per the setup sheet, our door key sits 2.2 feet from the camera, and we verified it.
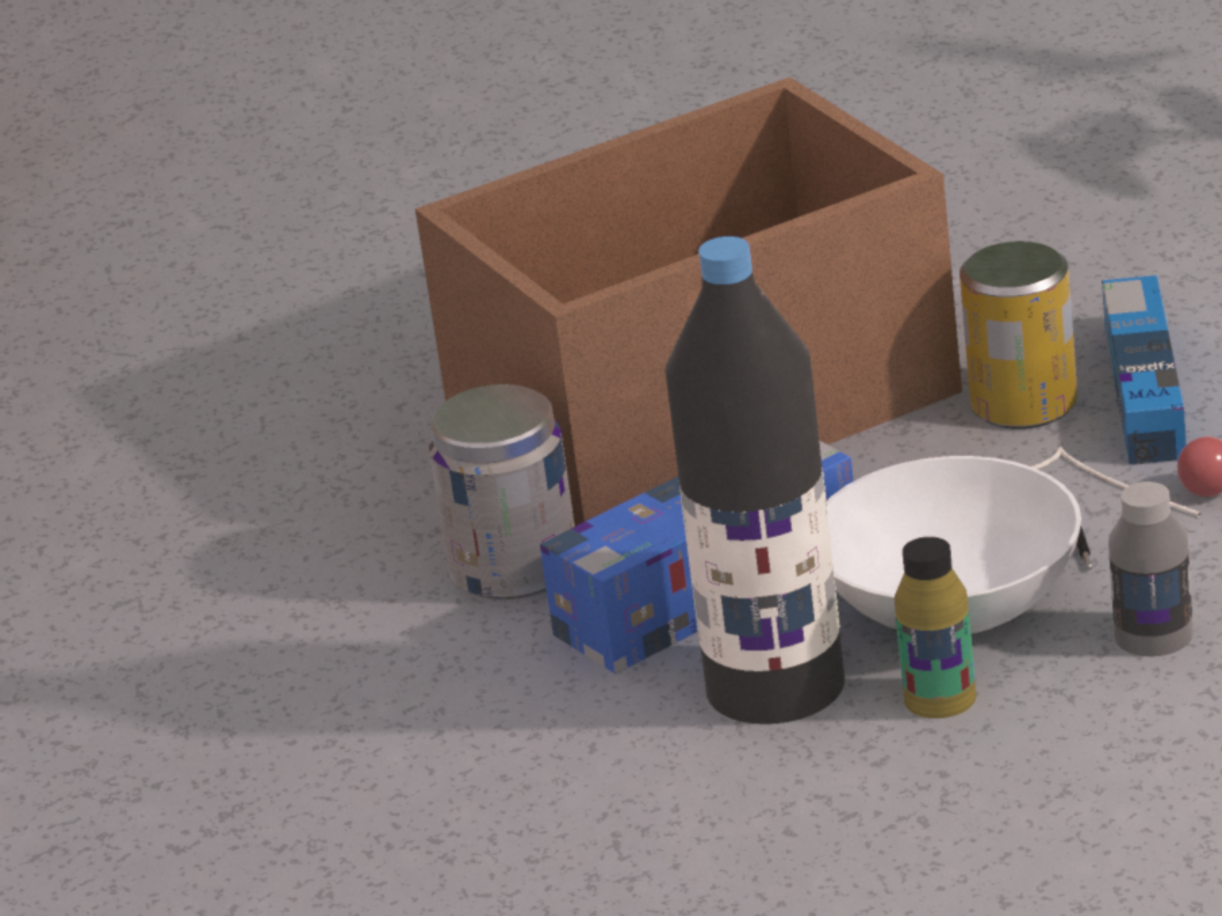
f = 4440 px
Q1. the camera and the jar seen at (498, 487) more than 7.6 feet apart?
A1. Yes

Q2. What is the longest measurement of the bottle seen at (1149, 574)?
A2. 0.4 feet

